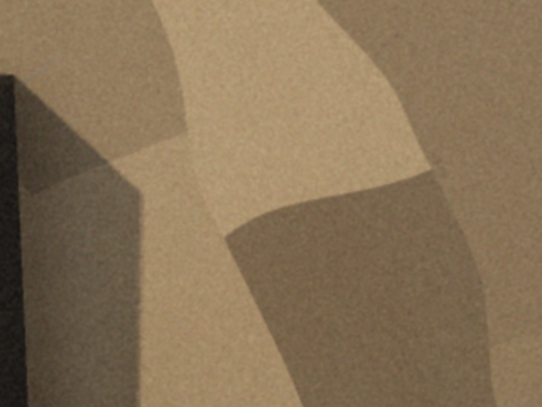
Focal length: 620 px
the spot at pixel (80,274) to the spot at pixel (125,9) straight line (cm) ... 5.4
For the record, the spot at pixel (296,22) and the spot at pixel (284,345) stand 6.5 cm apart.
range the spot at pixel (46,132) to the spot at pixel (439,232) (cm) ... 8
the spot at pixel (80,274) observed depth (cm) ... 12.9
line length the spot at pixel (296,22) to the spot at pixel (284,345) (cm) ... 6.5
